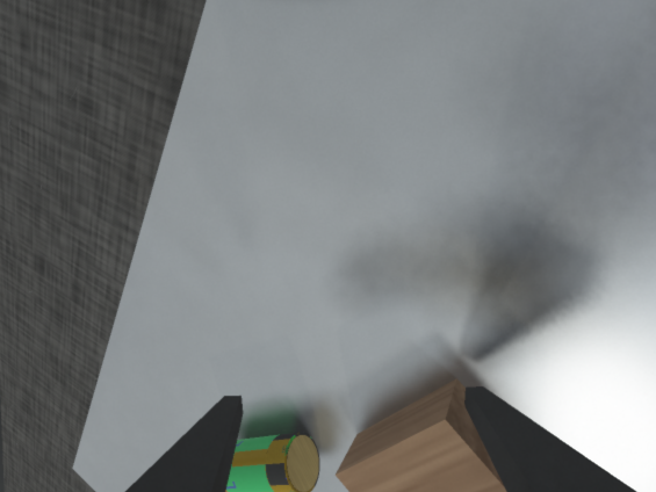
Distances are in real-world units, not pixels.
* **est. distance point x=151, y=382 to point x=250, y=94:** 17.8 centimetres
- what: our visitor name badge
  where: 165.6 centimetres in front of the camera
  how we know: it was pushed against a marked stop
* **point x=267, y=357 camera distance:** 20.8 centimetres
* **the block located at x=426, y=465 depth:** 15.6 centimetres
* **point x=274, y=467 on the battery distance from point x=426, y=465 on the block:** 7.2 centimetres
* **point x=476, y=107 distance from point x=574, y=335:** 8.2 centimetres
